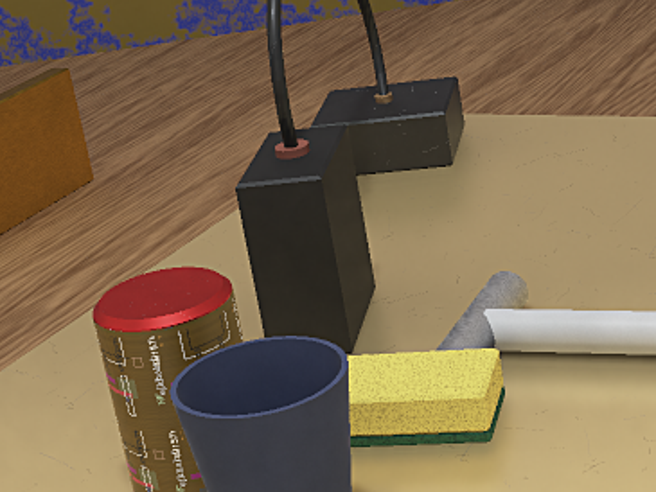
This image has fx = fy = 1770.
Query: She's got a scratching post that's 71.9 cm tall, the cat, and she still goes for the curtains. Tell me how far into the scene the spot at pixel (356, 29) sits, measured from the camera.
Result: 424.3 cm.
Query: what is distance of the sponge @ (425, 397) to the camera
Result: 94.1 cm.
